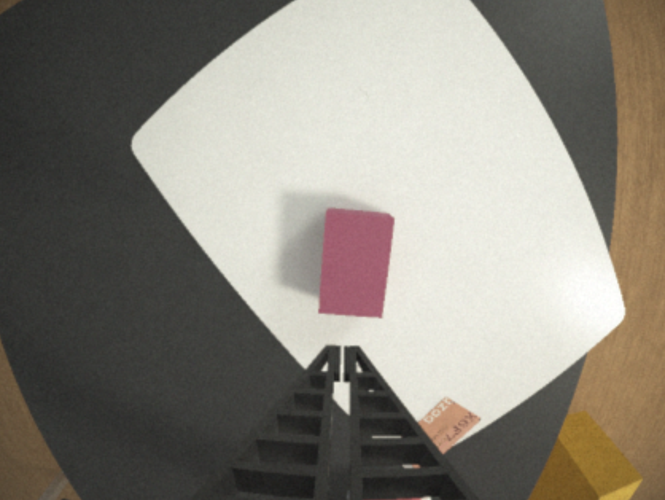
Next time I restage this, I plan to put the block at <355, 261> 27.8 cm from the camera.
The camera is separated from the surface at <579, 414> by 111 cm.
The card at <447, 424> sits 28.2 cm from the camera.
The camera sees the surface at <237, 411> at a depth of 28.4 cm.
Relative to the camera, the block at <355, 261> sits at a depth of 22.2 cm.
